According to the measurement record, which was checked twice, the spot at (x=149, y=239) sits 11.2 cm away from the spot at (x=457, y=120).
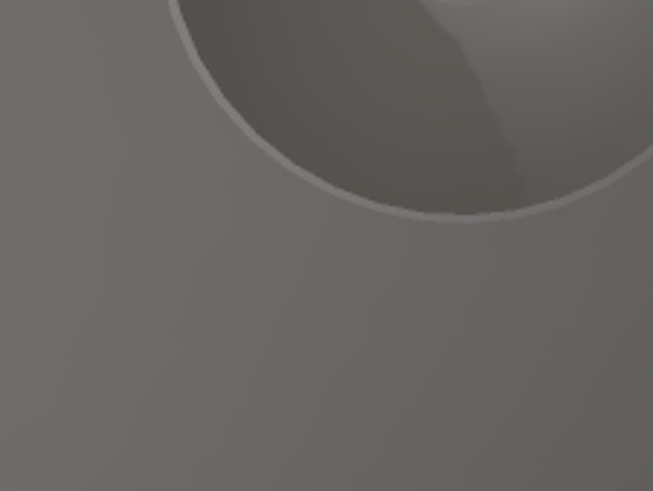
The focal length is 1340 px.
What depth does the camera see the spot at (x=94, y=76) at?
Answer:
40.6 cm
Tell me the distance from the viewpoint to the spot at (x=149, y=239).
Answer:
43 cm
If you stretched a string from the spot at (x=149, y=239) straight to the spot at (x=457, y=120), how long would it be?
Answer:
11.2 cm
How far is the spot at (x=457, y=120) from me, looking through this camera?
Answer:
37.4 cm
